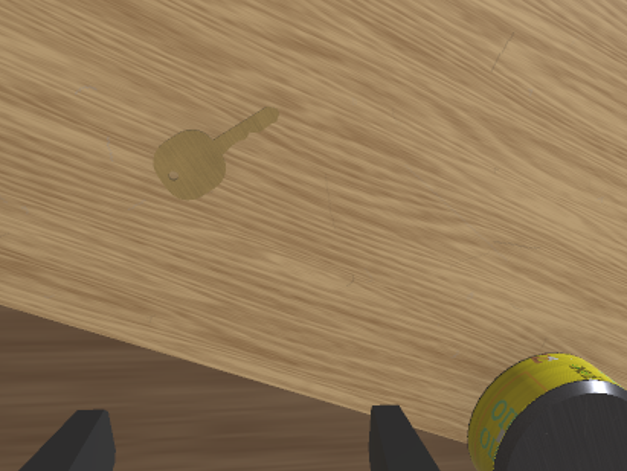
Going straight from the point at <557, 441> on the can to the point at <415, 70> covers 18.7 cm.
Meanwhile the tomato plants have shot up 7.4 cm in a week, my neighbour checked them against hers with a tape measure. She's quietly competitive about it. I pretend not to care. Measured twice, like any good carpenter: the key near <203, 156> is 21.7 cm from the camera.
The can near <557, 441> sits 25.6 cm from the camera.
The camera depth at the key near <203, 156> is 21.7 cm.
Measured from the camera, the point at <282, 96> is 22 cm away.
